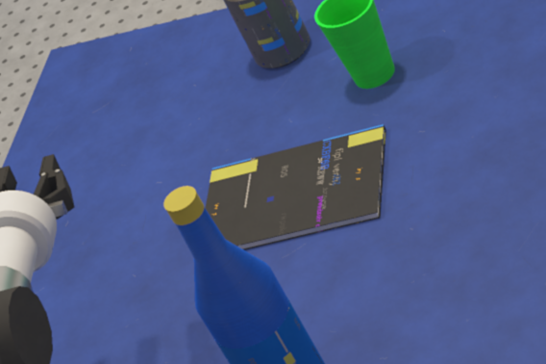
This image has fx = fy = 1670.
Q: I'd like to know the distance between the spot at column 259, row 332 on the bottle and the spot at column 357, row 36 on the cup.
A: 0.52m
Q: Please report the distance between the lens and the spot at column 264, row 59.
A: 2.04m
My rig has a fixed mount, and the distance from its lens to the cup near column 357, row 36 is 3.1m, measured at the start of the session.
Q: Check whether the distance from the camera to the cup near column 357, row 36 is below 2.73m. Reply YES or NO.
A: NO
